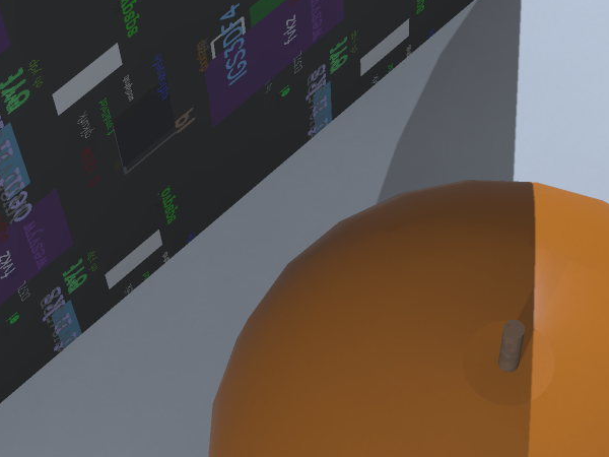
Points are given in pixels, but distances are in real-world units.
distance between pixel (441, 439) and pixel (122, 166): 3 inches
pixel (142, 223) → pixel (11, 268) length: 1 inch
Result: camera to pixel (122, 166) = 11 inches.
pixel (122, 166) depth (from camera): 11 inches
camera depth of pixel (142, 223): 12 inches
